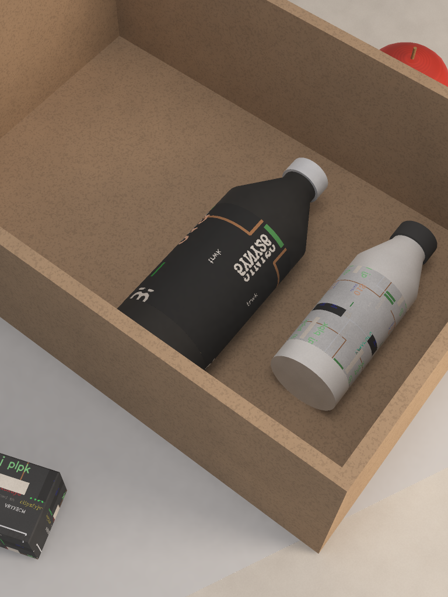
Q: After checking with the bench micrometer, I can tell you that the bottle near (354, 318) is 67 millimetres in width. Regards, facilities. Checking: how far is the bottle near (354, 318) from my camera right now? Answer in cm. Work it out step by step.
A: True span = 6.7 cm (from the question)
Endpoints: (330, 287), (389, 335)
Apparent span = √((389 - 330)² + (335 - 287)²) = 76 px
Focal length ≈ 900 px
Depth = focal length × true span / apparent span = 900 × 6.7 / 76 = 79.3 cm
